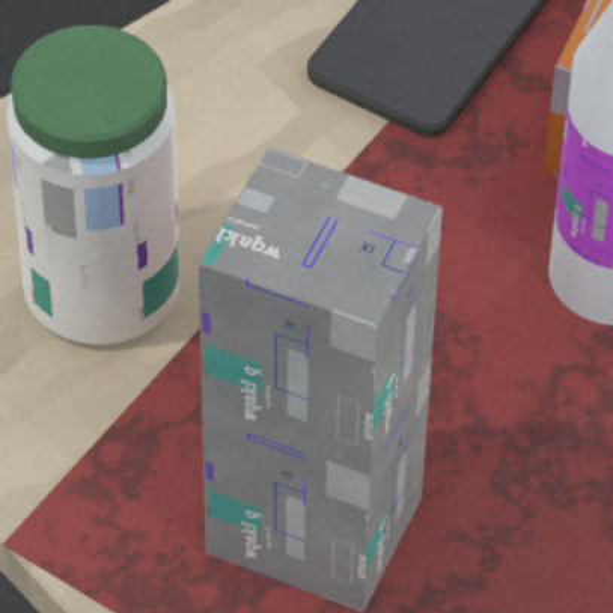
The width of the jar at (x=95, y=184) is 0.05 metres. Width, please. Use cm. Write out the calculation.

True span ≈ 5.0 cm, as given
Answer: 5.0 cm
